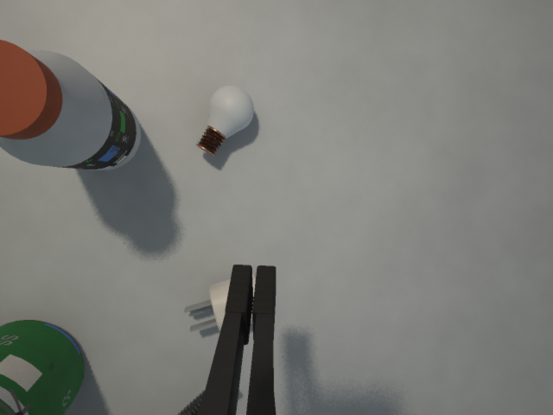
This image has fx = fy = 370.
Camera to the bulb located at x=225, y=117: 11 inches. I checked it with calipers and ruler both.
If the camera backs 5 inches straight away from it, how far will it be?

16 inches

